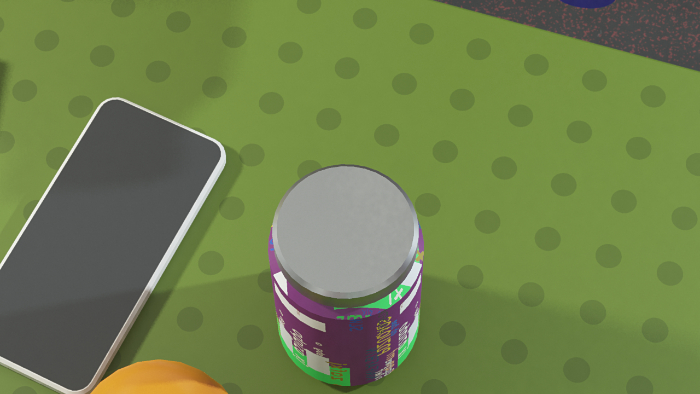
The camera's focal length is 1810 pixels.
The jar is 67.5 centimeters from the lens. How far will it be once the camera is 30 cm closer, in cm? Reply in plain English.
That comes to 37.5 cm.
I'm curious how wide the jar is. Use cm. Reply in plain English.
5.8 cm wide.
